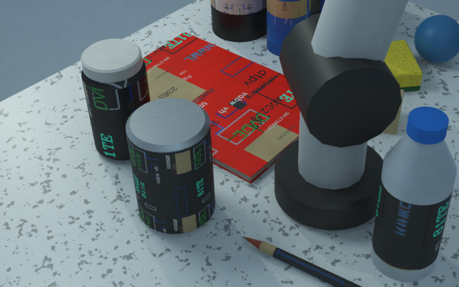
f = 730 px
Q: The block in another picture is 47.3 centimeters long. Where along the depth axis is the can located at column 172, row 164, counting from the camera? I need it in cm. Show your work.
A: Physical size ≈ 12.6 cm
Endpoints: (164, 98), (181, 233)
Apparent size = √((181 − 164)² + (233 − 98)²) = 136 px
Depth = focal length × physical size / apparent size = 730 × 12.6 / 136 = 67.6 cm
